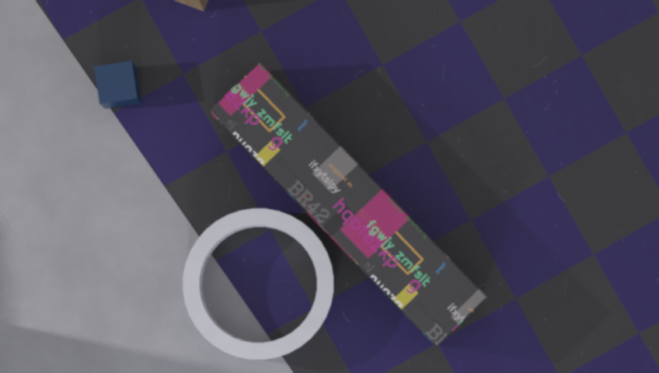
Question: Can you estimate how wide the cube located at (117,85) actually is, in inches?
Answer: In reality, the cube located at (117,85) is 1 inch wide.

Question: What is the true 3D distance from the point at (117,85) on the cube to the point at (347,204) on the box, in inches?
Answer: The straight-line distance between the point at (117,85) on the cube and the point at (347,204) on the box is 6.6 inches.

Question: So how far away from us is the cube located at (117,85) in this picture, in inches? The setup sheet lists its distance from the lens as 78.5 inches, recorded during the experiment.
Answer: The camera sees the cube located at (117,85) at a depth of 78.5 inches.

